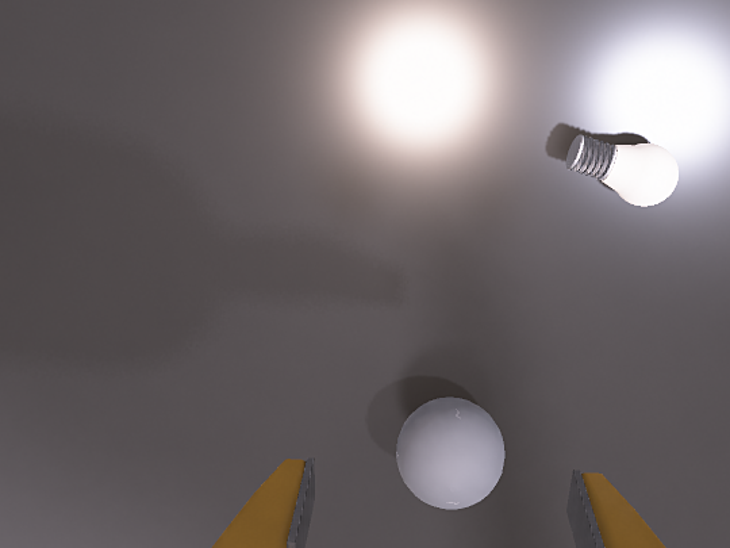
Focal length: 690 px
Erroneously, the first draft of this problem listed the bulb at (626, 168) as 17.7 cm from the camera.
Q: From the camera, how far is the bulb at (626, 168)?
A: It's about 21.1 cm away.
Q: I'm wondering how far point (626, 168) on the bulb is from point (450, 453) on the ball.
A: approx 11 cm
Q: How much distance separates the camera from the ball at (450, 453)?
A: That's 23.6 cm.
